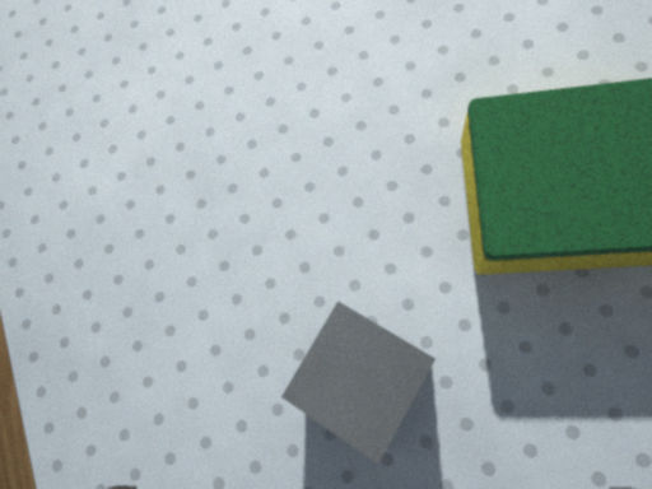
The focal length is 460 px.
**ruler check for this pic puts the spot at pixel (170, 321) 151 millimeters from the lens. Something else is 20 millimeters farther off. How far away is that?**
171 millimeters.

